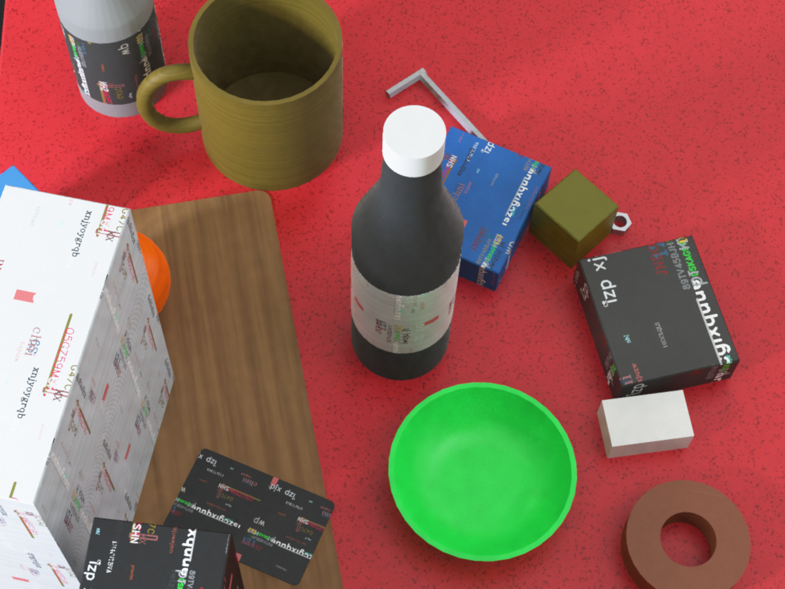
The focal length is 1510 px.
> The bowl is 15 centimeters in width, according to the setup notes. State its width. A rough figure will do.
15 centimeters.
